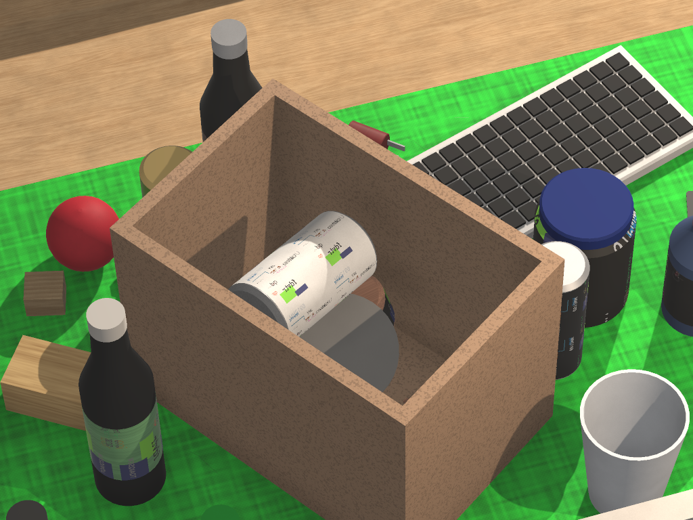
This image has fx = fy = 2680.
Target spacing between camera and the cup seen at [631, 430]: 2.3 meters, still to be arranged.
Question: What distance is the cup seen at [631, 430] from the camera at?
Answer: 2.2 meters

